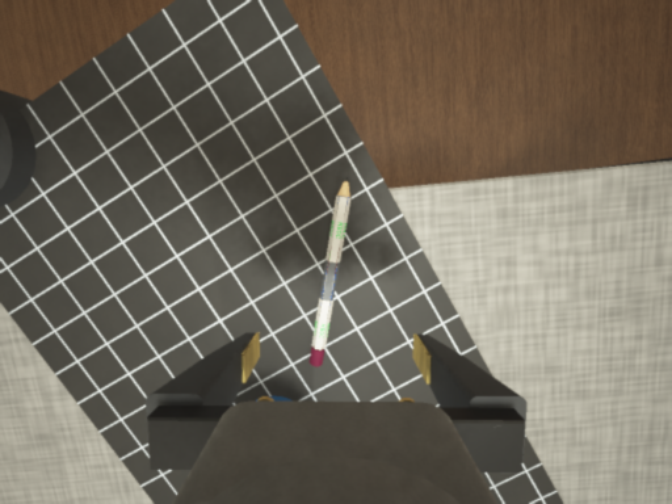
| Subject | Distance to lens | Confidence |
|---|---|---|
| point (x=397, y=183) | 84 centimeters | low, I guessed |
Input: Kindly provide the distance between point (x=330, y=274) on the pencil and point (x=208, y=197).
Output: about 10.7 centimeters
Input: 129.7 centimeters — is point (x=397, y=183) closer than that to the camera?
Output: yes
